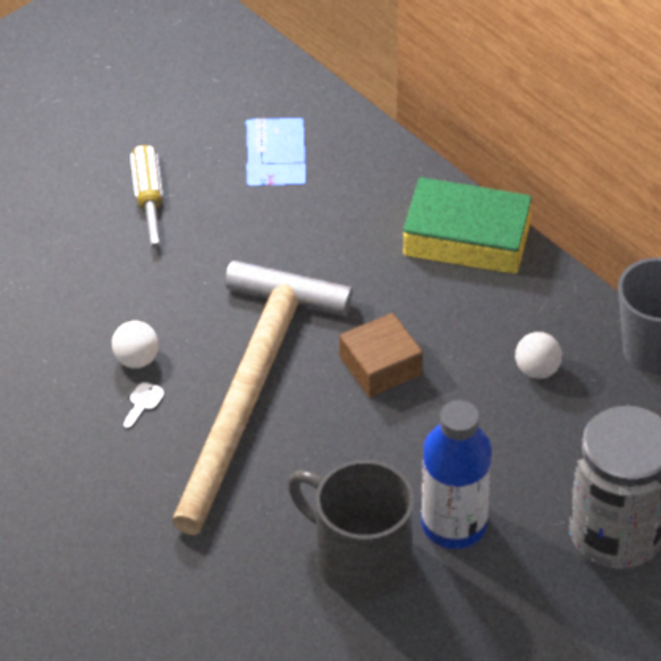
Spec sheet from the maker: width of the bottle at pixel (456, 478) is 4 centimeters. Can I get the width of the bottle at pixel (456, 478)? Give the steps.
Actual span ~ 4.0 cm, as given
There's nothing to calculate: the width is 4.0 cm.
